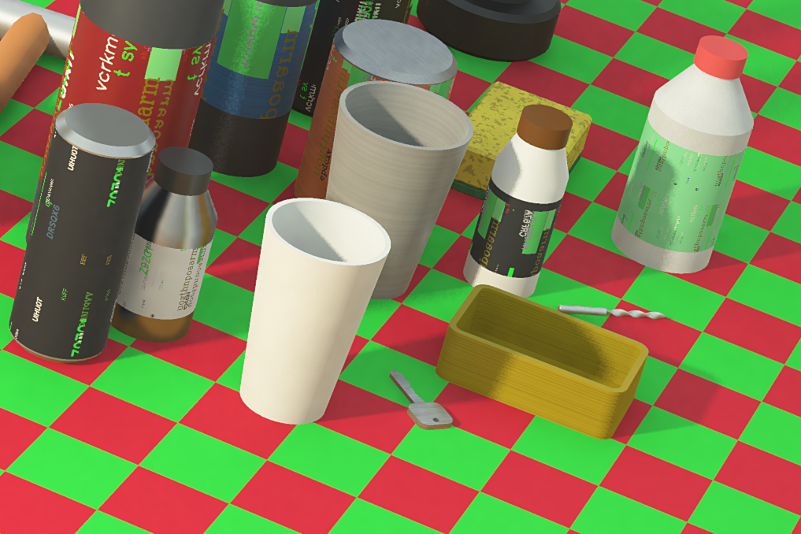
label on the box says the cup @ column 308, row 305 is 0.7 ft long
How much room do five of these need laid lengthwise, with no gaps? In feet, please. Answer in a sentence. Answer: Going by the figure you gave, it's 3.5 ft.
